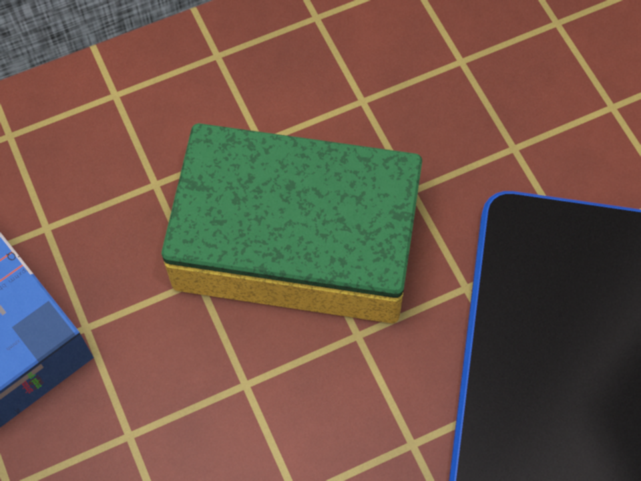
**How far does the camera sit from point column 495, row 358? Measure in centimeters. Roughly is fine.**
41 centimetres

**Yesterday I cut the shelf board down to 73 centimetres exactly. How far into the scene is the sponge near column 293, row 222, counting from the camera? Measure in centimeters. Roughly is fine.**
41 centimetres

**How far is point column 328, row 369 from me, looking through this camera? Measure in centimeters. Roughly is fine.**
42 centimetres

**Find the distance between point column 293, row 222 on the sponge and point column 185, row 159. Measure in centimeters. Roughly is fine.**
5 centimetres

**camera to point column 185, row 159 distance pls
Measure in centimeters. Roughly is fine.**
42 centimetres

